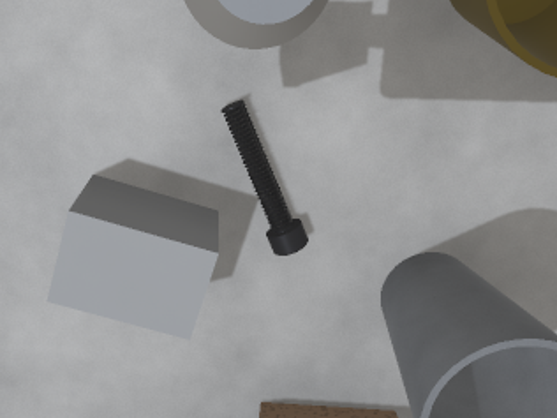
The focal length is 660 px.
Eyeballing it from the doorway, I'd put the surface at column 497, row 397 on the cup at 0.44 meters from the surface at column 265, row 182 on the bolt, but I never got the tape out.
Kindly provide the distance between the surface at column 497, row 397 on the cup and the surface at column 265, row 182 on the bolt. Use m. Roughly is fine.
0.14
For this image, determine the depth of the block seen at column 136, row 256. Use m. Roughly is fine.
0.27
